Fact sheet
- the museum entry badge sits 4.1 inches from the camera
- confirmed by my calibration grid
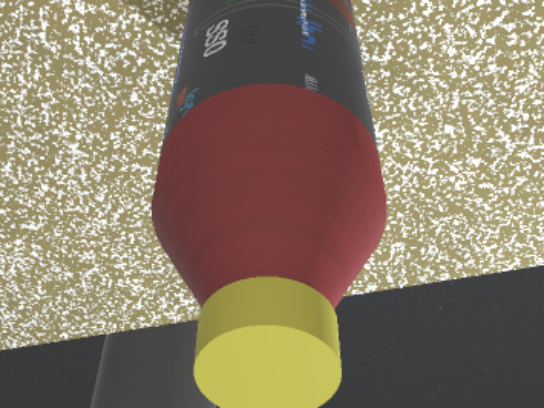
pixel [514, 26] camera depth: 11.3 inches
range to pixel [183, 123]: 7.6 inches
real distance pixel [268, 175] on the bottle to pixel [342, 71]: 2 inches
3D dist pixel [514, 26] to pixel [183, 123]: 5.9 inches
